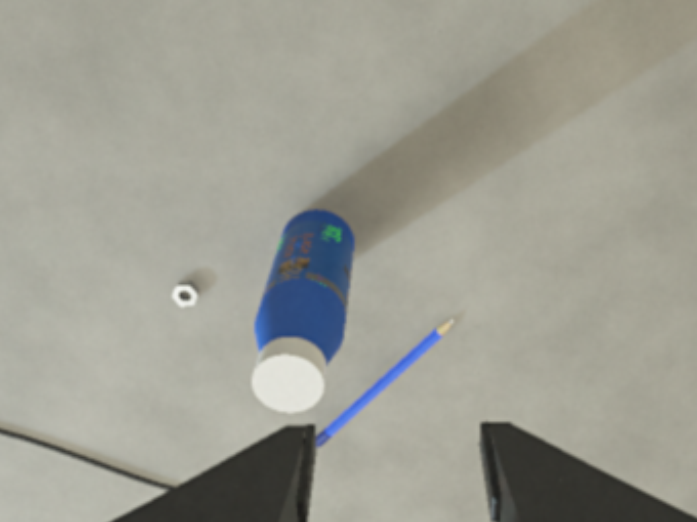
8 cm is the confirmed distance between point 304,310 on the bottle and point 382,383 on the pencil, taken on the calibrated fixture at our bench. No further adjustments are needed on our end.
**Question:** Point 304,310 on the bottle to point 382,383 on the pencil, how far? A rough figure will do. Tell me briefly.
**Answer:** I get 8 cm.

